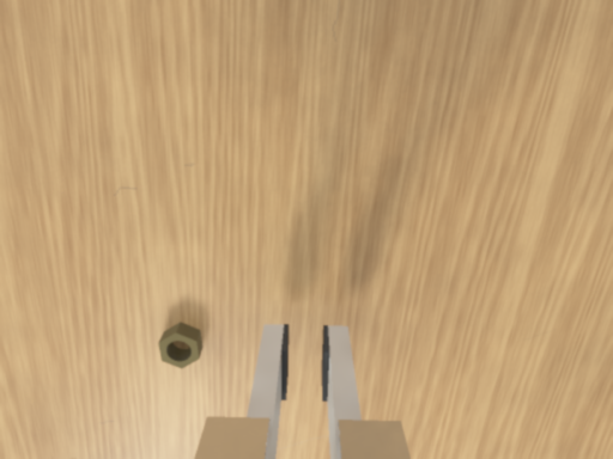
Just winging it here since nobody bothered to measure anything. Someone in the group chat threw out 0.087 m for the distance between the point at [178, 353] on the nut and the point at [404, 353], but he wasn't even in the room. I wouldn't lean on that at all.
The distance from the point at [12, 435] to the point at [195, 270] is 0.129 m.
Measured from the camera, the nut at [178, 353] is 0.183 m away.
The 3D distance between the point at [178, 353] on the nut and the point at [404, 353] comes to 0.101 m.
